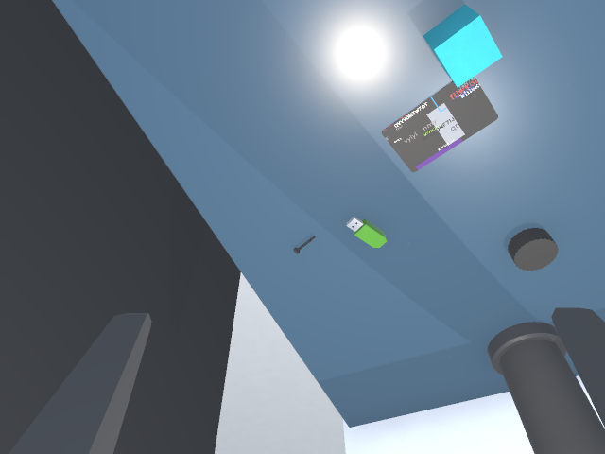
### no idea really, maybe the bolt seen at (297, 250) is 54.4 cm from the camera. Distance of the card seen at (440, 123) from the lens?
39.2 cm

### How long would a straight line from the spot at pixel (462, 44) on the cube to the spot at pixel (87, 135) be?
61 cm

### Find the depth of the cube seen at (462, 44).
31.9 cm

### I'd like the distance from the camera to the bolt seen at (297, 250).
47.3 cm

